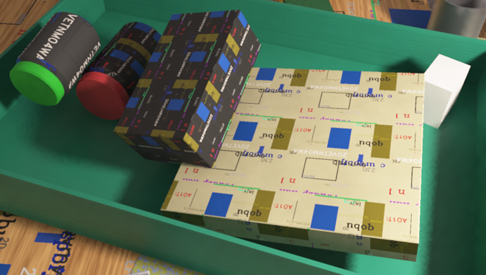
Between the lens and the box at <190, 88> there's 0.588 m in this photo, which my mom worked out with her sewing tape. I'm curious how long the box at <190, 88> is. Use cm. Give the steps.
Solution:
Distance = 58.8 cm (given)
Endpoints: (158, 161), (218, 11)
Size in the image = sqrt((218 - 158)^2 + (161 - 11)^2) = 162 px
Focal length: about 510 px
True size = distance * size in the image / focal length = 58.8 * 162 / 510 = 18.7 cm
